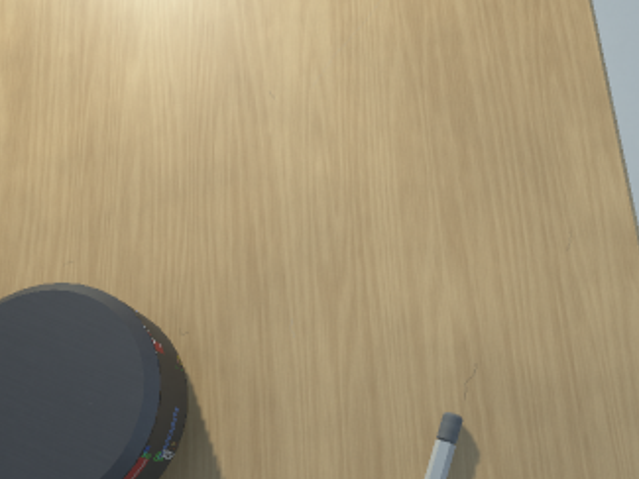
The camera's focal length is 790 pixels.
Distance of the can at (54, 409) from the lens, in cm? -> 28 cm from the camera.
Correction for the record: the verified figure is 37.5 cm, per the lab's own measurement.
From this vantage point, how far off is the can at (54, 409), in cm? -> According to the information above, 37.5 cm.
